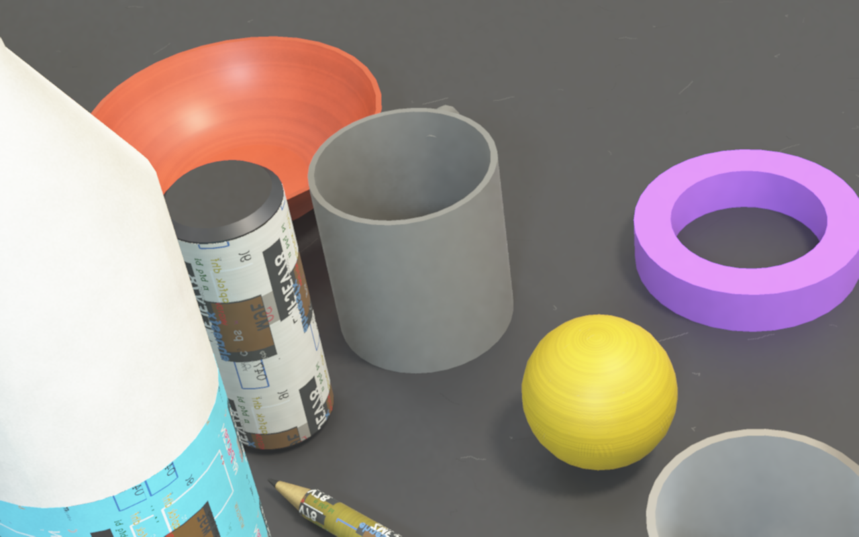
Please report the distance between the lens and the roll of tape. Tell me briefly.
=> It's about 64.3 centimeters away.
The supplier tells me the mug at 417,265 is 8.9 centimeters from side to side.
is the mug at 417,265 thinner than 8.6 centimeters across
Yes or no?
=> No.
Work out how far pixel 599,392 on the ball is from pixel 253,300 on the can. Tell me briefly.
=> It comes to 15.5 centimeters.
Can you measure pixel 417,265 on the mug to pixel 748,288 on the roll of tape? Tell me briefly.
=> Straight line: 16.5 centimeters.
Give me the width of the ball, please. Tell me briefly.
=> 6.8 centimeters wide.
